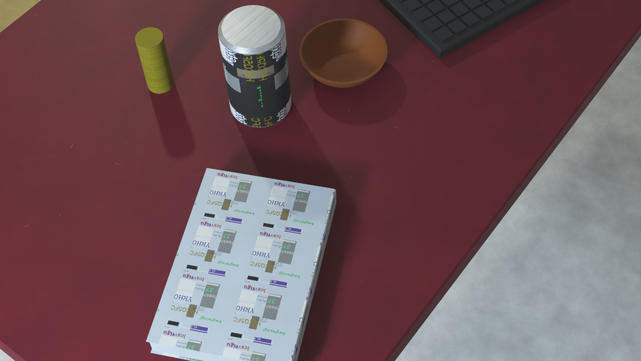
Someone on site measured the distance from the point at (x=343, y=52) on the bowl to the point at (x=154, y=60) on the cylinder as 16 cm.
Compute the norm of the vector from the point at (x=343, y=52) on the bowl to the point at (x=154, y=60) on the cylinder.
16 cm
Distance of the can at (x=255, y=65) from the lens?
70.4 cm
